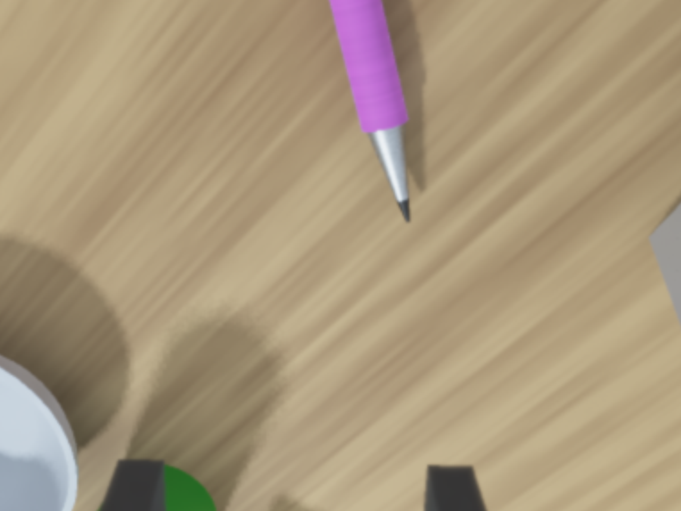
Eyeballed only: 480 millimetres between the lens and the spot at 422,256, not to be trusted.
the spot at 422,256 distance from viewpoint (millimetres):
287
